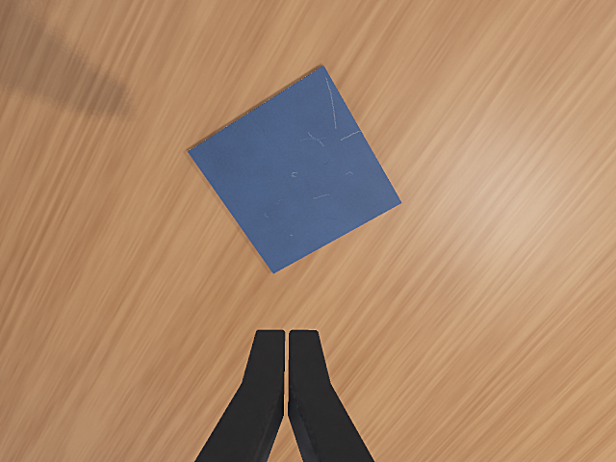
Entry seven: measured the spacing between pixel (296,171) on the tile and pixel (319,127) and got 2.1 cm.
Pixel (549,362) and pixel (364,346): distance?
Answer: I get 9.3 cm.
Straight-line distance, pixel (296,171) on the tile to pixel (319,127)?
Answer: I'll go with the given 2.1 cm.
